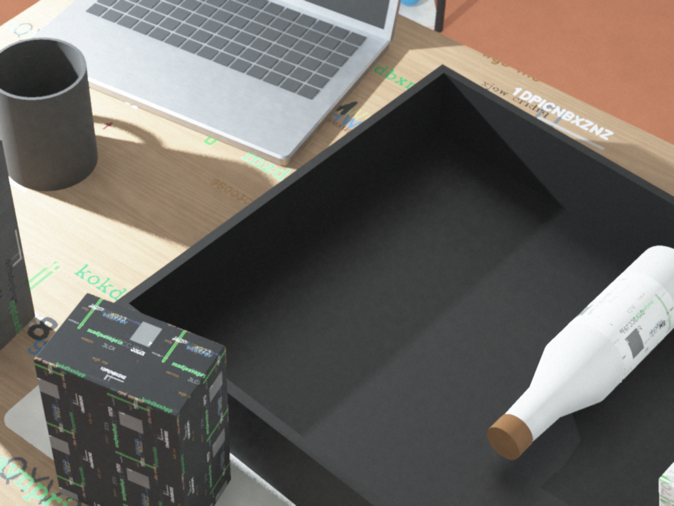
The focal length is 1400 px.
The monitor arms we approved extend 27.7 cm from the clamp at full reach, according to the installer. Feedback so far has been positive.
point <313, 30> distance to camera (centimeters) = 140.6
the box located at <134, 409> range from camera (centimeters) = 90.8
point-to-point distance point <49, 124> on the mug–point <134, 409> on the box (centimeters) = 37.8
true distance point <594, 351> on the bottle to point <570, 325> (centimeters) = 3.7
